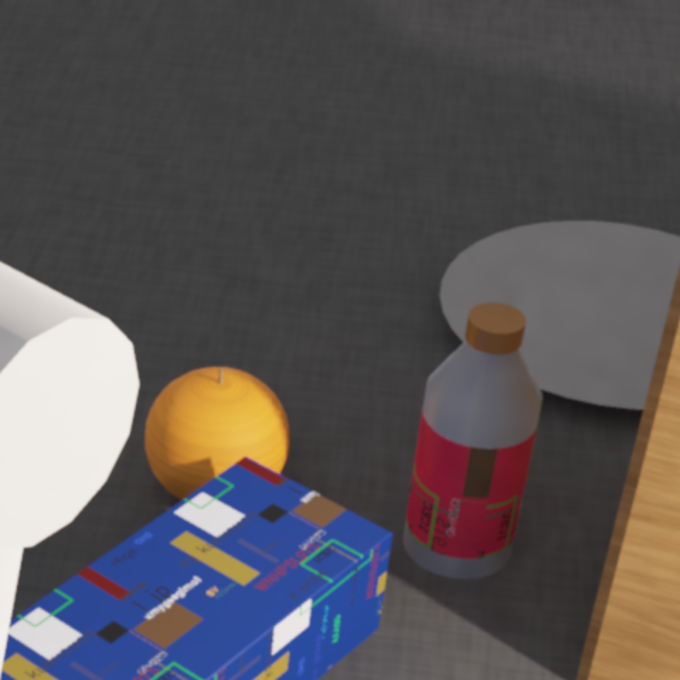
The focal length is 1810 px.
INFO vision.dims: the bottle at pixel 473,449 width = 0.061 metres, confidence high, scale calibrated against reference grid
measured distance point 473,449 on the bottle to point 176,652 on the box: 0.213 metres
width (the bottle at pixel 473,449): 0.061 metres
